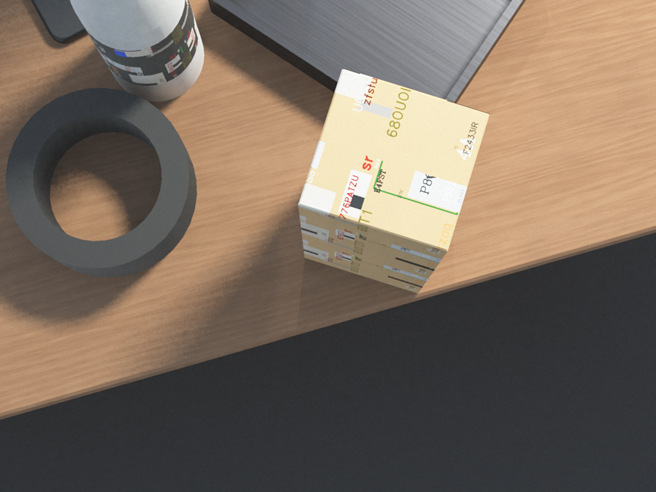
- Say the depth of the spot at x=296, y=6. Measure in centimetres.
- 84.2 centimetres.
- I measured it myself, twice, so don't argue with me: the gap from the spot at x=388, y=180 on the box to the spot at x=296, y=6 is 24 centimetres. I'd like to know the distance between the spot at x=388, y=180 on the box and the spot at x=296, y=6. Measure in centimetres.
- 24 centimetres.
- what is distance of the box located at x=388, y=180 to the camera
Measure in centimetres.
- 59.5 centimetres.
